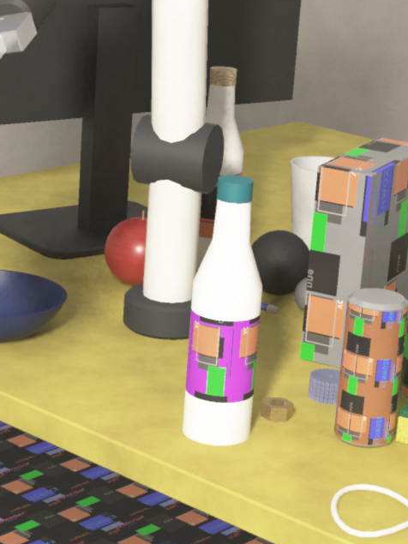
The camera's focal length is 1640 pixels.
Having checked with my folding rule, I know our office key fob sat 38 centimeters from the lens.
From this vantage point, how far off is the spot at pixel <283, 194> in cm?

227 centimetres

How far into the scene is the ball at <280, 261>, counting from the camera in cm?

180 centimetres

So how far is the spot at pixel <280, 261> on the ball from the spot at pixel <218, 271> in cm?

42 centimetres

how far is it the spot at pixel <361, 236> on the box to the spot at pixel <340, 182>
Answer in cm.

5 centimetres

